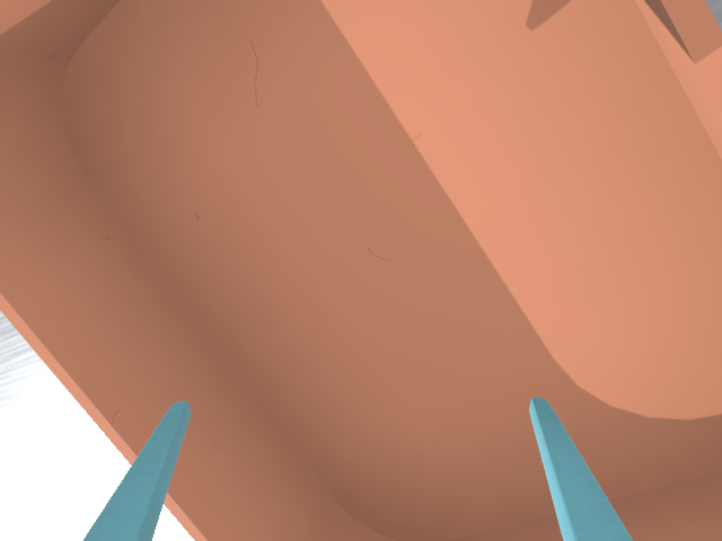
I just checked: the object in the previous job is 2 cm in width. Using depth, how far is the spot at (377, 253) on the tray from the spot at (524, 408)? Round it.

5 cm

